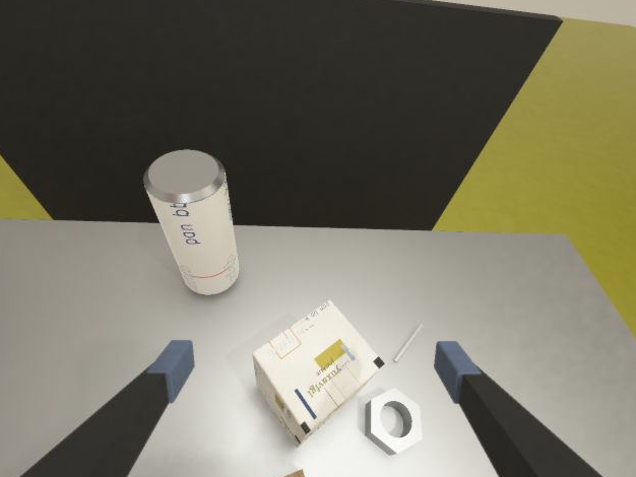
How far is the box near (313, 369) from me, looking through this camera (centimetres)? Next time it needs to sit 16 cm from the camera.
20 cm
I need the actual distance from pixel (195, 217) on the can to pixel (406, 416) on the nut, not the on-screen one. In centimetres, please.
22 cm
